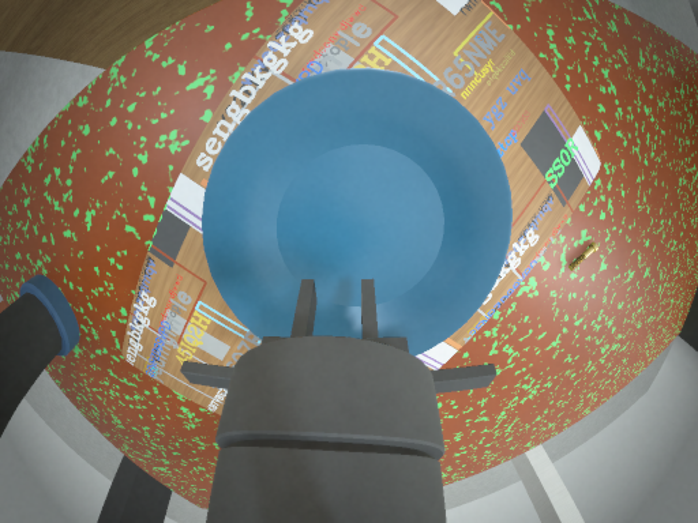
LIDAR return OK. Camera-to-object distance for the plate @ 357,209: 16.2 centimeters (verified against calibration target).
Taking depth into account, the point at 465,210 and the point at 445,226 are 1.7 centimeters apart.
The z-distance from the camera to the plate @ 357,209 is 16.2 centimeters.
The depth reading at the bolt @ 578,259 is 19.4 centimeters.
